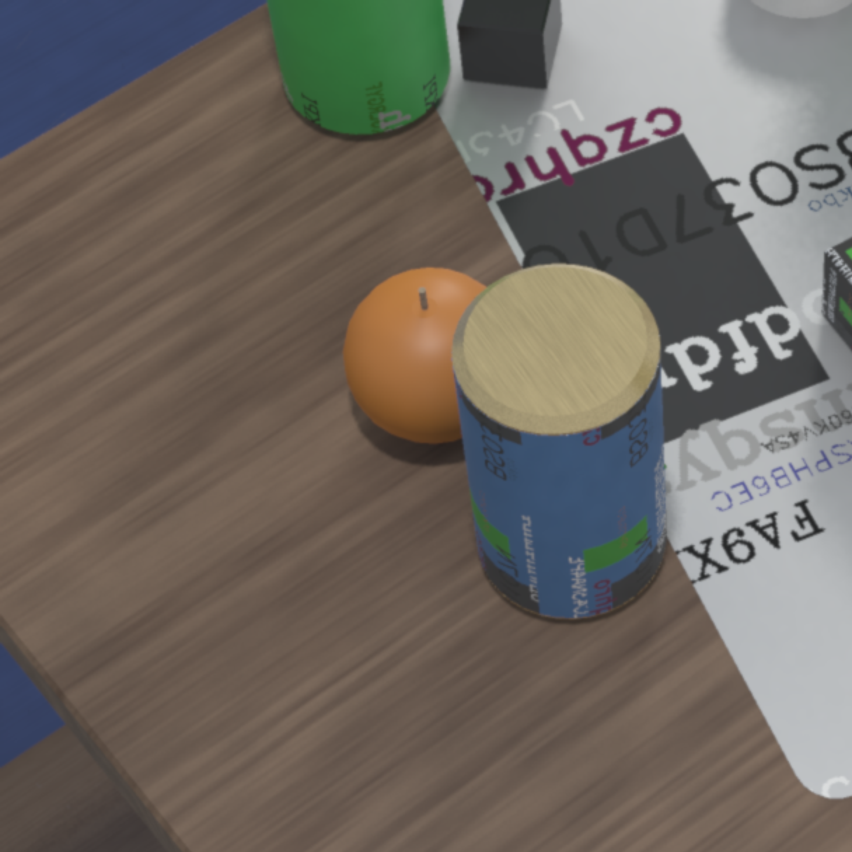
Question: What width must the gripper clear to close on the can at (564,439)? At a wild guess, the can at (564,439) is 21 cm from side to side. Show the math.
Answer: Distance from the camera ≈ 94.8 cm
Opposite edges: (465, 452), (661, 430)
Span in the image = √((661 - 465)² + (452 - 430)²) = 197 px
Focal length ≈ 2940 px
True span = distance from the camera · span in the image / focal length = 94.8 · 197 / 2940 = 6.4 cm
